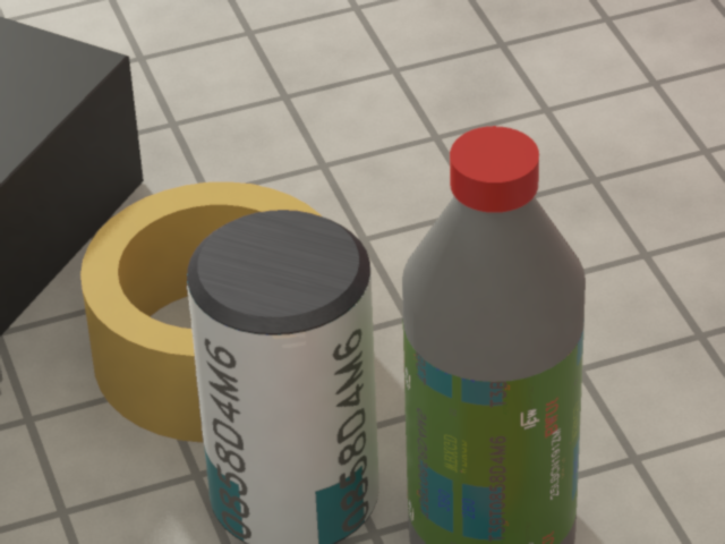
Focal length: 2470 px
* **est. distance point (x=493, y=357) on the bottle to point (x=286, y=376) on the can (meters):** 0.079
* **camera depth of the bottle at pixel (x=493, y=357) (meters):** 0.843
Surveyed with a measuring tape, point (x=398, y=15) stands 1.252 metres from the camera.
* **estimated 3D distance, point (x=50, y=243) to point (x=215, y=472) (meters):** 0.176
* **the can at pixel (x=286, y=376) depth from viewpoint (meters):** 0.913
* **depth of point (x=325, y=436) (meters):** 0.939
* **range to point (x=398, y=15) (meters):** 1.252
